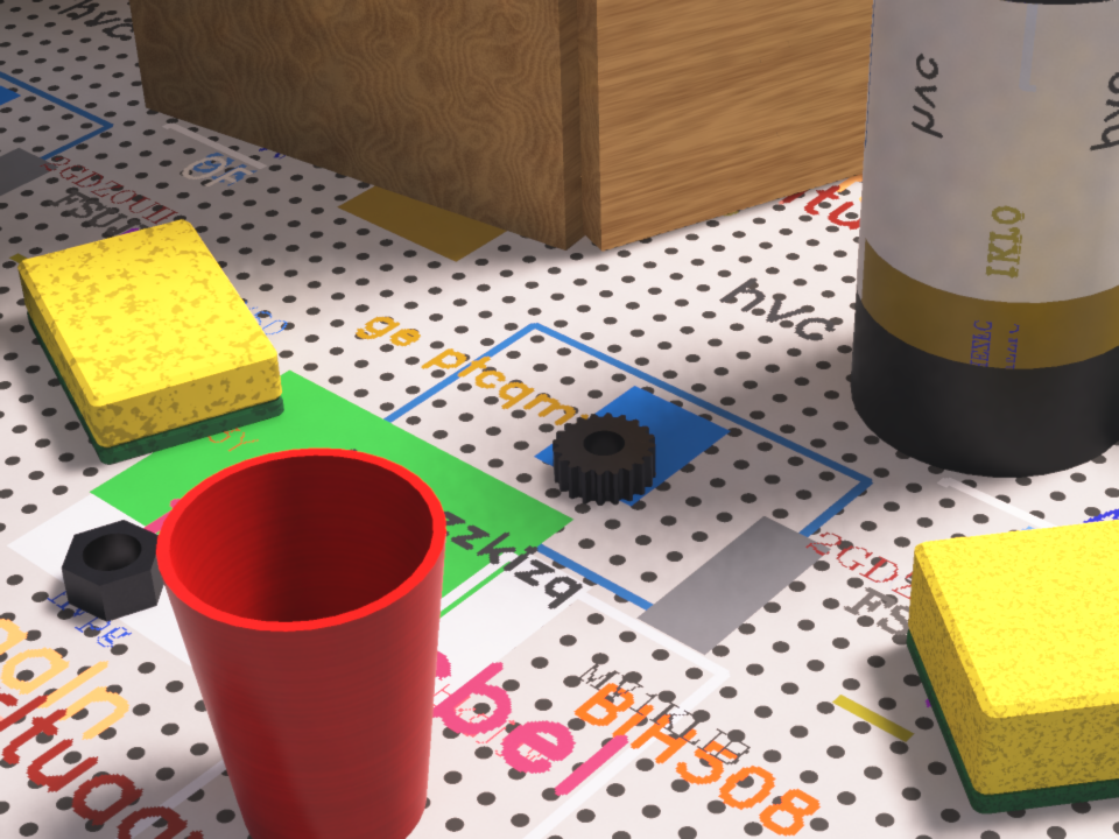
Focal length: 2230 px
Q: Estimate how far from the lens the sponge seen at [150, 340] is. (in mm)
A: 697 millimeters
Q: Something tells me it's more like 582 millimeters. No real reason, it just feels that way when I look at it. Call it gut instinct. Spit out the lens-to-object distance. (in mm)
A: 697 millimeters
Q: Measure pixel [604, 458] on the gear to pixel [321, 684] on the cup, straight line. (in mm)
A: 179 millimeters
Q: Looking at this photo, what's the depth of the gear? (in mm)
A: 663 millimeters
